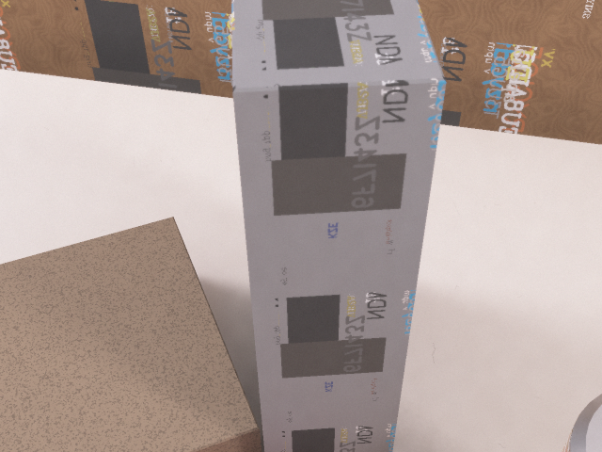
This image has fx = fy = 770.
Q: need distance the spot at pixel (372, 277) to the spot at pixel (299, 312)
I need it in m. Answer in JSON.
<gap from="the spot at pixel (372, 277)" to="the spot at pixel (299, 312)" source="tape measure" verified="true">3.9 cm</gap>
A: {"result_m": 0.039}
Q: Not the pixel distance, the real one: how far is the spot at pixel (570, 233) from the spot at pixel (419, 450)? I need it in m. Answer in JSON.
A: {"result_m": 0.25}
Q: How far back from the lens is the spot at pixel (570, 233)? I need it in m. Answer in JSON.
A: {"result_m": 0.65}
